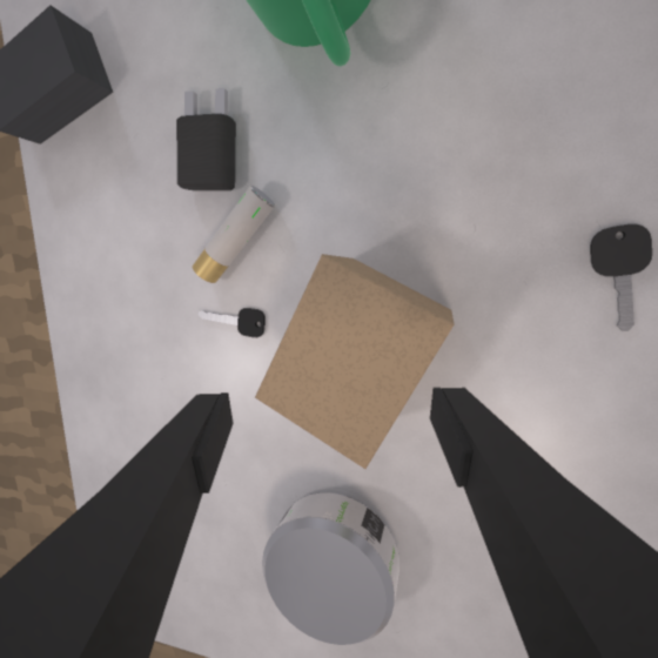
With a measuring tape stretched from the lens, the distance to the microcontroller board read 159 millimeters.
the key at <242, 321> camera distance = 247 millimeters
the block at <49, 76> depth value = 233 millimeters
